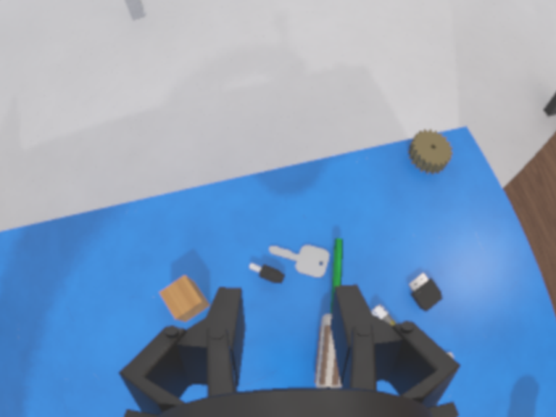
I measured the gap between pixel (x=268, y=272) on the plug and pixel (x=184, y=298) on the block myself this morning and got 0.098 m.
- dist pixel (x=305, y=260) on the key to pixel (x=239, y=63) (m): 1.801
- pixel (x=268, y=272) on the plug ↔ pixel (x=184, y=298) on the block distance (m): 0.098
